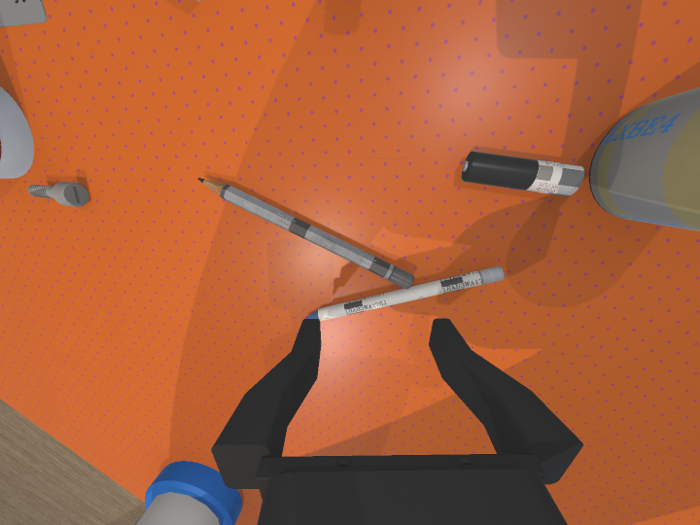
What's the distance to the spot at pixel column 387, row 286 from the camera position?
Roughly 16 centimetres.
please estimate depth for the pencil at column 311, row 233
I'd say 14.7 centimetres.
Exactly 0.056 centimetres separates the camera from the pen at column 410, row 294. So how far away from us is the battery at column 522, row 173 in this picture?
That's 11.8 centimetres.
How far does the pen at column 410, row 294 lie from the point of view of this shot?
I think there's been a mix-up: it looks like 15.1 centimetres, not 0.056 centimetres.
